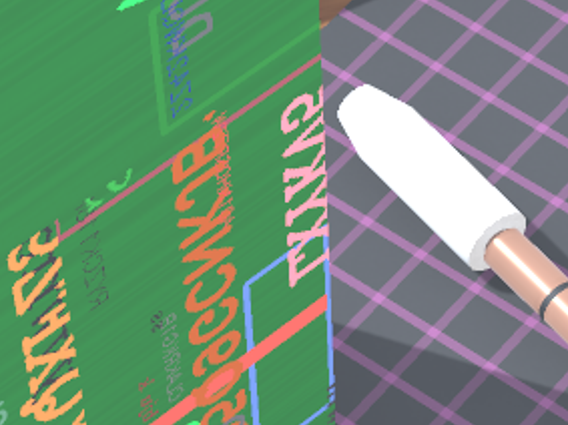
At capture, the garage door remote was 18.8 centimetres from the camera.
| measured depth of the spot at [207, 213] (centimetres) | 33.1 |
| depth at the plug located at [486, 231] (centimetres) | 42.2 |
